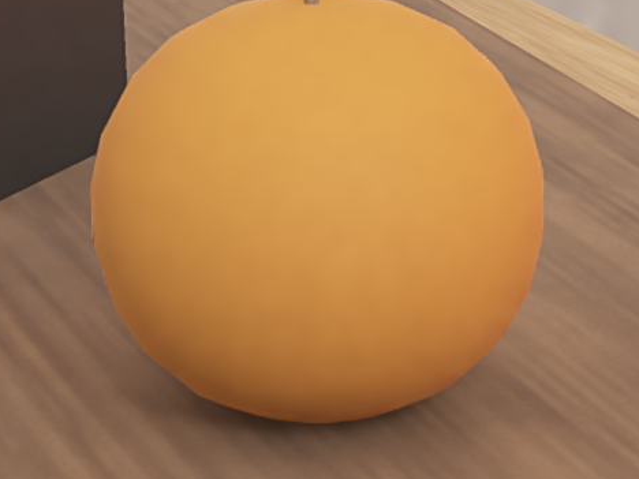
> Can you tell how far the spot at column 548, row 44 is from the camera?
77.8 centimetres
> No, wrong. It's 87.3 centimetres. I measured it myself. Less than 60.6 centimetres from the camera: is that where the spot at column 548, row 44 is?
Nope
